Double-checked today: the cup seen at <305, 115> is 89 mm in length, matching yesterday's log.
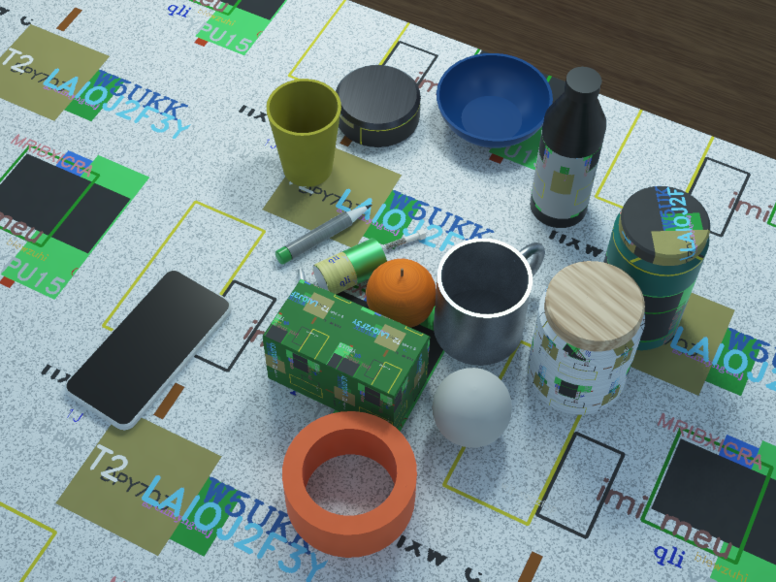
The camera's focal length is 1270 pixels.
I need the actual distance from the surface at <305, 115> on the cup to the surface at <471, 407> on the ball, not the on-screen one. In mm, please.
about 313 mm

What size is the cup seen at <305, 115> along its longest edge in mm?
89 mm

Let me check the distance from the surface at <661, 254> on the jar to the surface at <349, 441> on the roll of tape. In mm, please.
about 261 mm

